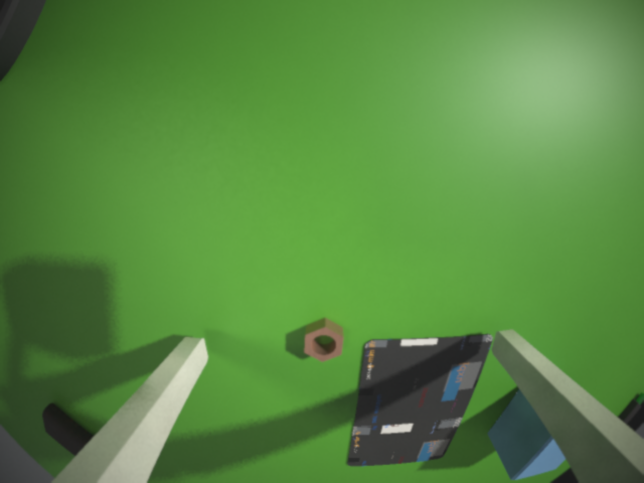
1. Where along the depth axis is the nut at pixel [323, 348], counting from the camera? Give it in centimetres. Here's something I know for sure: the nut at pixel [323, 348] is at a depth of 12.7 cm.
12.7
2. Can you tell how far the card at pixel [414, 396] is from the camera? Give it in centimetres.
13.9
